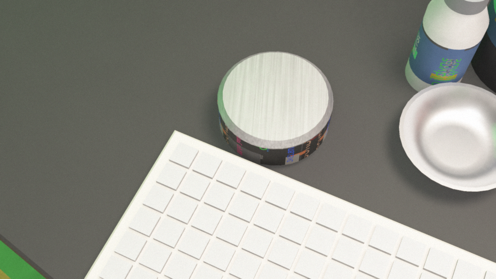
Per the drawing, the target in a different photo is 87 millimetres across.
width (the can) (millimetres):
82
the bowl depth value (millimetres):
477
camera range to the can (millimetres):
453
